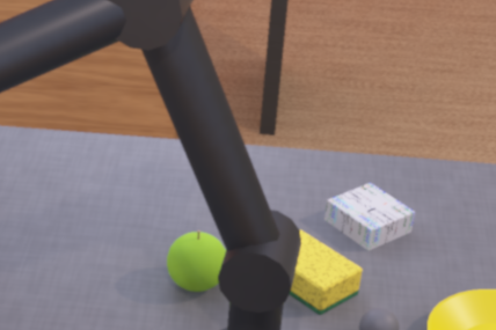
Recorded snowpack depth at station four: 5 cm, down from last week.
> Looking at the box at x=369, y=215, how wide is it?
8 cm
